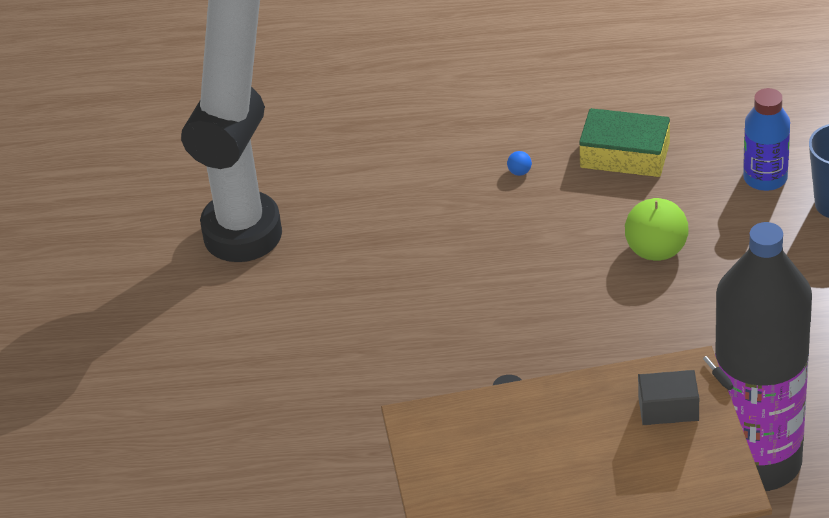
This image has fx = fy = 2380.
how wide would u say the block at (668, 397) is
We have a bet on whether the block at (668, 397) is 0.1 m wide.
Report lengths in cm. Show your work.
Distance ≈ 197.6 cm
Opposite edges: (638, 399), (698, 395)
Span in the image = √((698 - 638)² + (399 - 395)²) = 60 px
True span = distance × span in the image / focal length = 197.6 × 60 / 2380 = 5.0 cm
